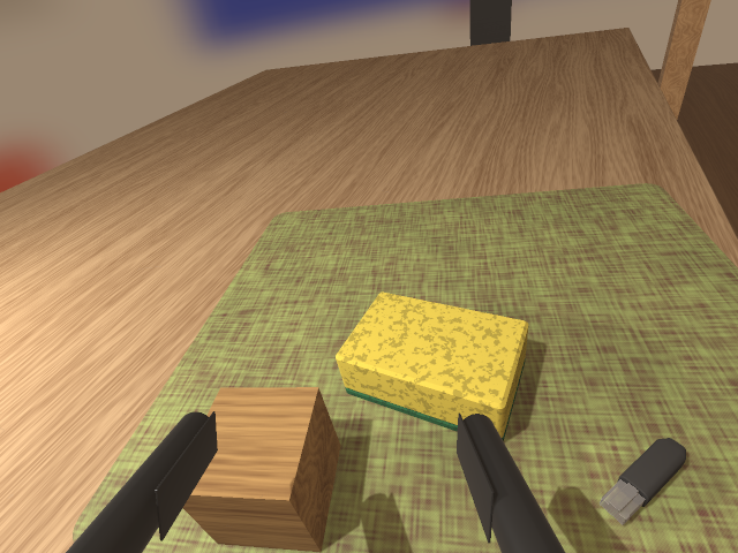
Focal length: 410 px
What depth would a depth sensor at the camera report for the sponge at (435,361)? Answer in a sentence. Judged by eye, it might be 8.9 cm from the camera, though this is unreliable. I'd estimate 23.6 cm.
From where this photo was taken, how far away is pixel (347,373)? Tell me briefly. Depth: 25.7 cm.
